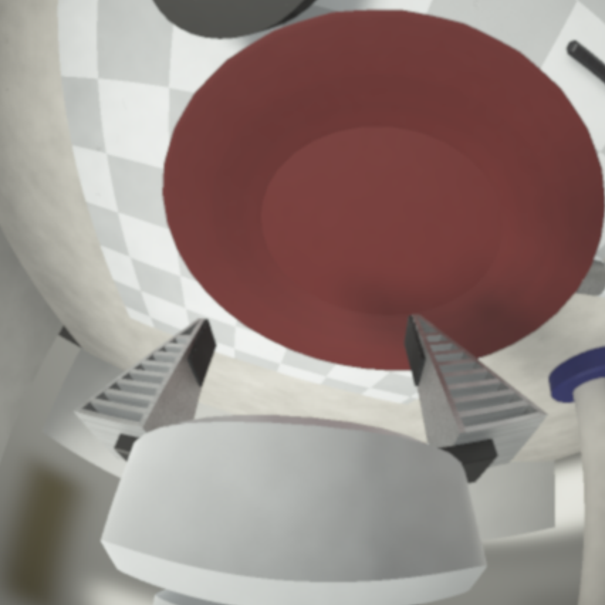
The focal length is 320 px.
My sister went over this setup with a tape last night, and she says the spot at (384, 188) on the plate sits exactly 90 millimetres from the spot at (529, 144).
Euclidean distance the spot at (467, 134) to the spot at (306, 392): 456 millimetres.
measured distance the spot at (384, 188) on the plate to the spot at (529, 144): 90 millimetres.
